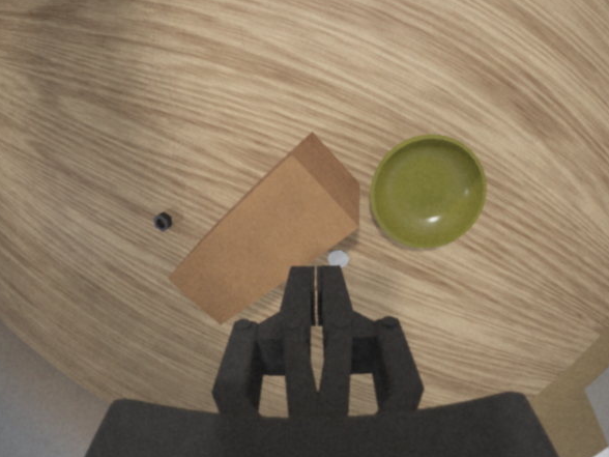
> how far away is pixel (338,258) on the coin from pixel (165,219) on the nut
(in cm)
Roughly 16.4 cm.
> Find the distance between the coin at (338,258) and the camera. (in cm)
Roughly 26.9 cm.
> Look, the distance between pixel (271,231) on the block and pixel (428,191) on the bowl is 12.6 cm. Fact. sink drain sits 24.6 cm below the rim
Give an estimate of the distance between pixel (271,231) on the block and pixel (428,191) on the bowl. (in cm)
12.6 cm.
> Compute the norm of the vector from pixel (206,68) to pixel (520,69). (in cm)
Roughly 24.1 cm.
